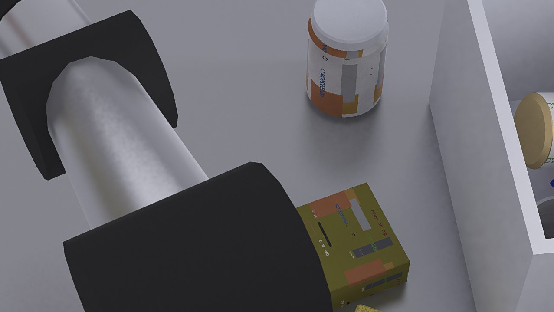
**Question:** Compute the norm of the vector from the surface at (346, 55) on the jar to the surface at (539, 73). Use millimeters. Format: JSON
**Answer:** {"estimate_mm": 197}

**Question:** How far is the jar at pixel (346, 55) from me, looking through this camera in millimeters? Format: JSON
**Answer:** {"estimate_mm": 1229}

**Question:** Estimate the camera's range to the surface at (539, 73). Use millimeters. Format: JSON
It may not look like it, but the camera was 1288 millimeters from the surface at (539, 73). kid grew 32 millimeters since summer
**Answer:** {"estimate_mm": 1288}

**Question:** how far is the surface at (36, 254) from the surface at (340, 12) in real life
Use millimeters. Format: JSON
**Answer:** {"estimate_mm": 354}

